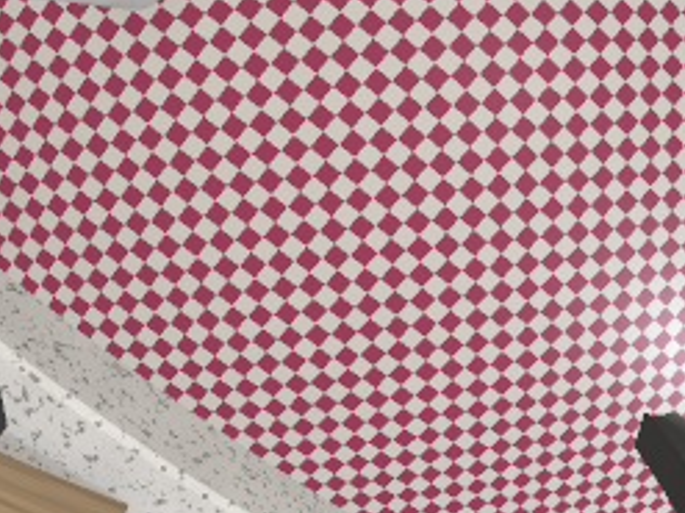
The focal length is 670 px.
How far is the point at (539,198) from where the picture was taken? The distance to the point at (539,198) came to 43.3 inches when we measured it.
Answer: 43.3 inches
